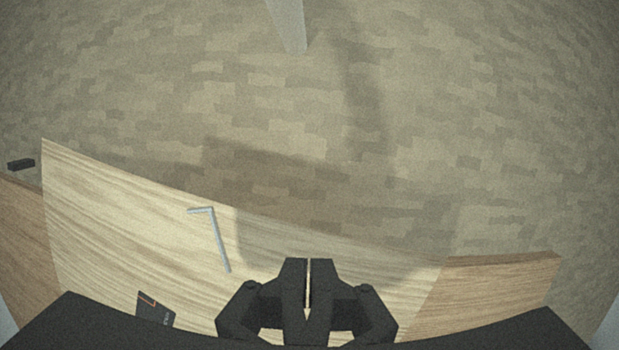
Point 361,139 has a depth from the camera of 40.4 inches.
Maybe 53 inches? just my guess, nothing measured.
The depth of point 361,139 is 40.4 inches.
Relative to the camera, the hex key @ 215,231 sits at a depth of 8.3 inches.
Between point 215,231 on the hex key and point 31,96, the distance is 84.3 inches.
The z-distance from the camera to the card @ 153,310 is 9.4 inches.
